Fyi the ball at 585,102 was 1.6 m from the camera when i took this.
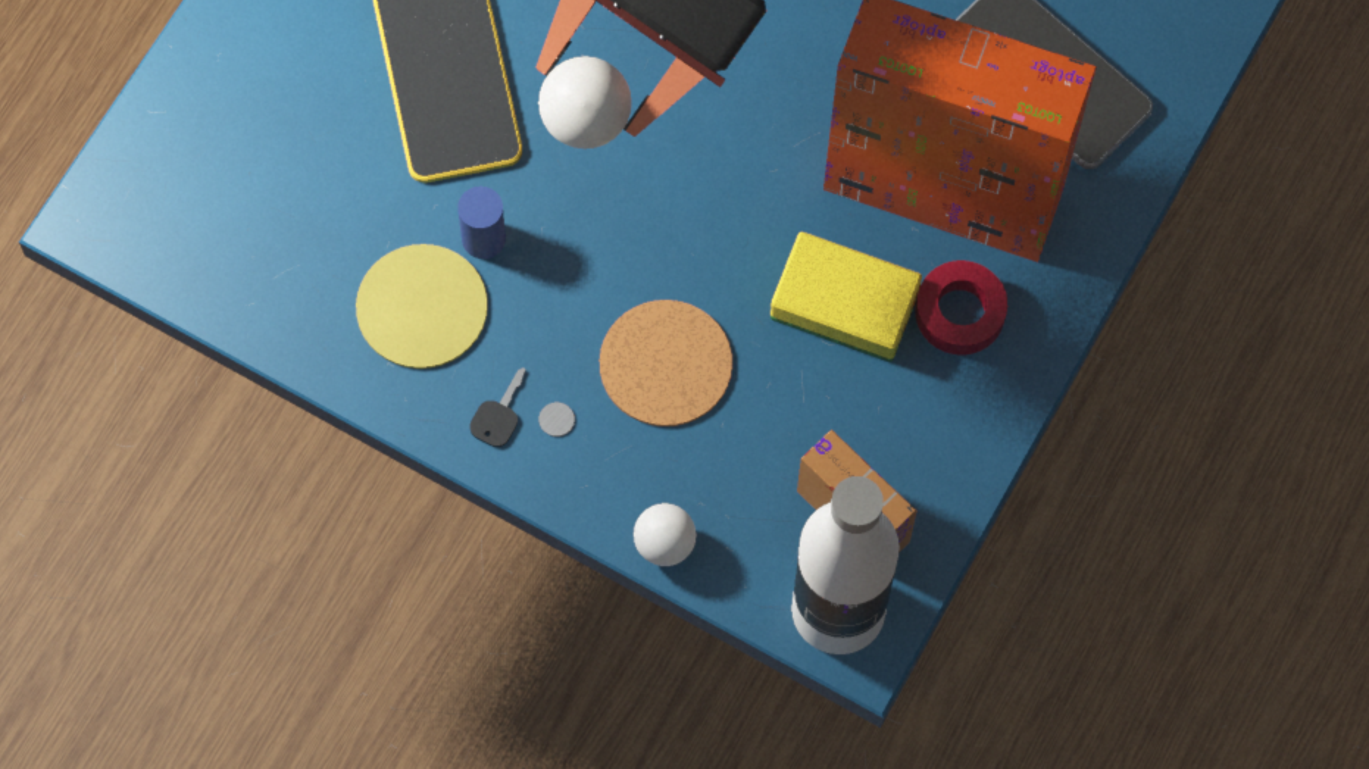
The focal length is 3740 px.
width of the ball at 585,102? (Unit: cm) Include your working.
Distance from the camera ≈ 160.0 cm, as given
Edges: (540, 102), (631, 102)
Size in pixels = 631 - 540 = 91 px
Physical size = distance from the camera × size in pixels / focal length = 160.0 × 91 / 3740 = 3.9 cm
